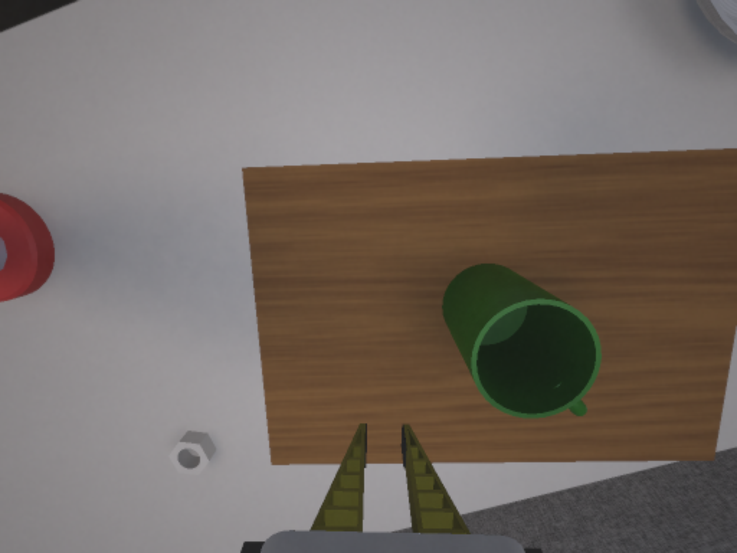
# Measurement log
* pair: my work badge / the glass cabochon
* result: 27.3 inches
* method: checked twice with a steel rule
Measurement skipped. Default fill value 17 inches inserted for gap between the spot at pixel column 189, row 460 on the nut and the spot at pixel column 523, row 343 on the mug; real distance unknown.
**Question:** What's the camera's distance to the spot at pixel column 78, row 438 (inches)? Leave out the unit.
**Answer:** 14.7

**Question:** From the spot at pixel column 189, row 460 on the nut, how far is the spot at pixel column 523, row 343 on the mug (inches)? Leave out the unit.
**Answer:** 12.5

